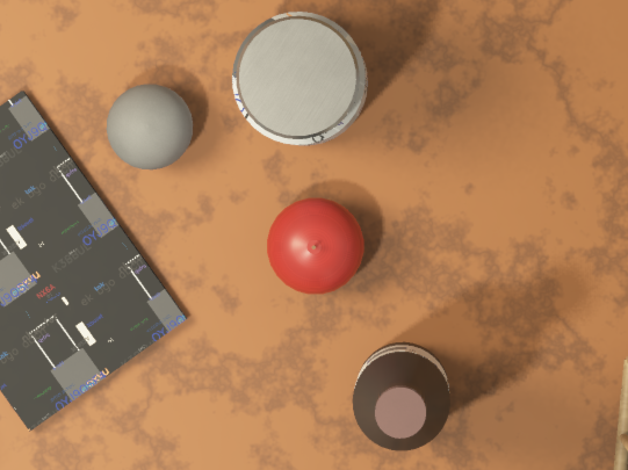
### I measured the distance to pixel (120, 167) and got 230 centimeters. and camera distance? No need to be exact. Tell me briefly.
The depth of pixel (120, 167) is 230 centimeters.

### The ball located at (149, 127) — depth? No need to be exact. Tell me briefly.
Along the camera's viewing axis, the ball located at (149, 127) is 224 centimeters out.

